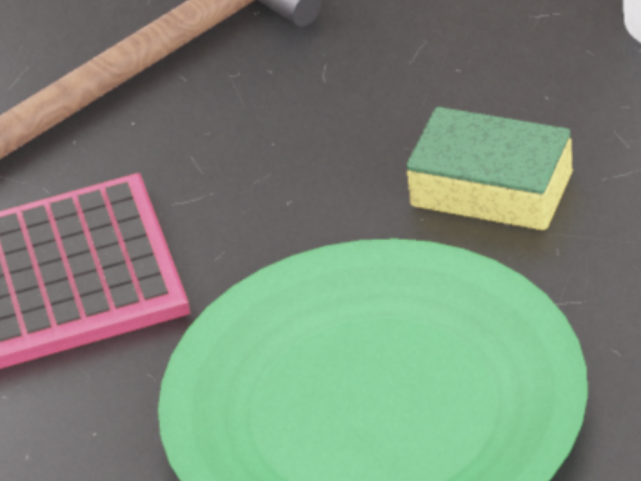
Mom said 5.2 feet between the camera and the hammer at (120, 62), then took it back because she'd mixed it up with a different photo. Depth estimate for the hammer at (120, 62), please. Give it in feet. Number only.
5.5
